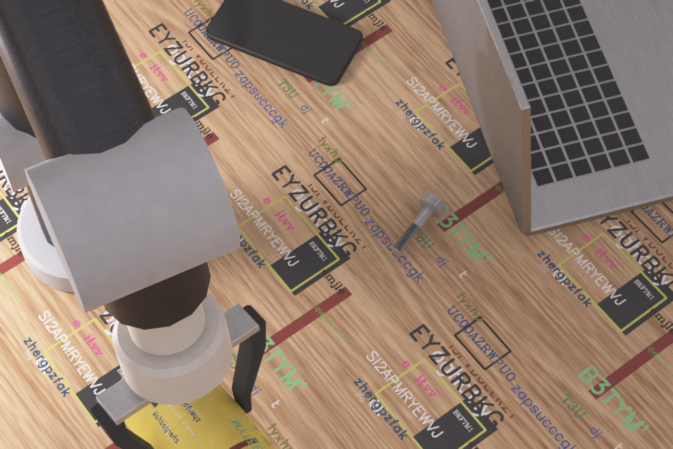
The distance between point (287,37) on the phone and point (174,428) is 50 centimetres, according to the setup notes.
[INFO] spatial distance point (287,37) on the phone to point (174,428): 50 centimetres
